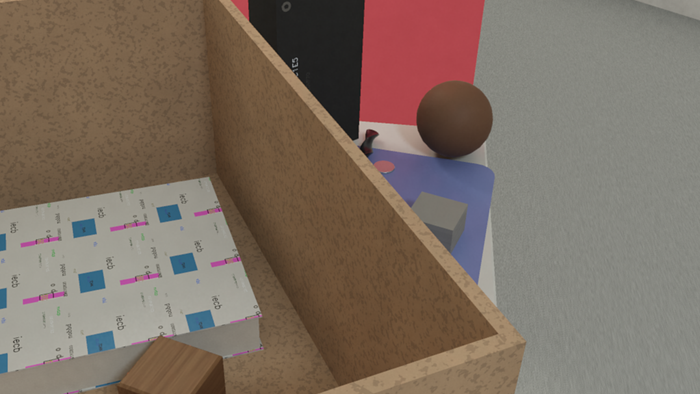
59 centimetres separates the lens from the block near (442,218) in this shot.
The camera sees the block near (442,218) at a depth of 59 centimetres.
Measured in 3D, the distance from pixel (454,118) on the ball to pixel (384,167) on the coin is 7 centimetres.
